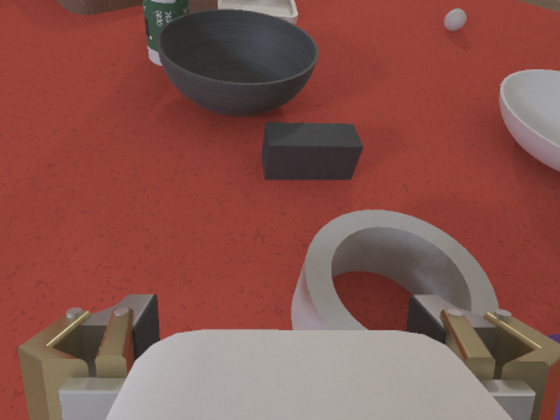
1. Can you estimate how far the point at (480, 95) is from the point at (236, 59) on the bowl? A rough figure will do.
Approximately 28 cm.
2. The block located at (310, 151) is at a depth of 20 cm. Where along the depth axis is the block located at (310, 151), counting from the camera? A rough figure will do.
20 cm from the camera.
